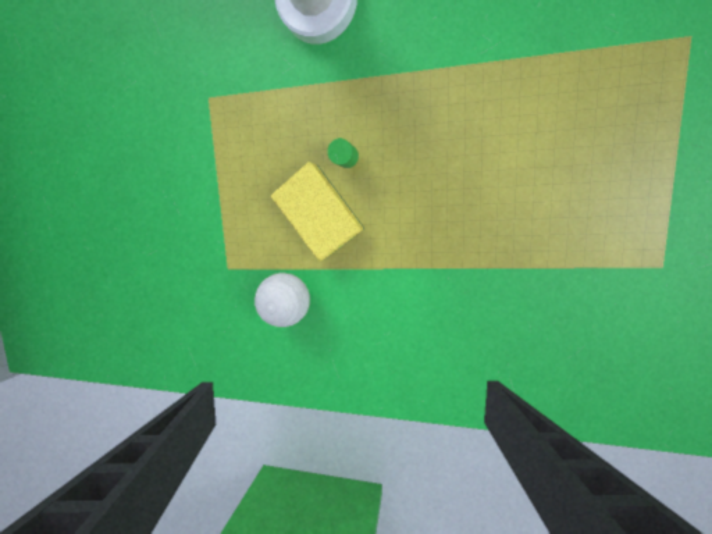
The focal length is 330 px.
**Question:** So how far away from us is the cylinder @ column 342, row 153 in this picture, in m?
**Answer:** 0.36

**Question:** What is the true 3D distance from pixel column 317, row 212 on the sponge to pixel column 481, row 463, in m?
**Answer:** 1.441

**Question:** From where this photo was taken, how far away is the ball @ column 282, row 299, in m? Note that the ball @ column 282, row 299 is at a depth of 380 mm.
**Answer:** 0.38

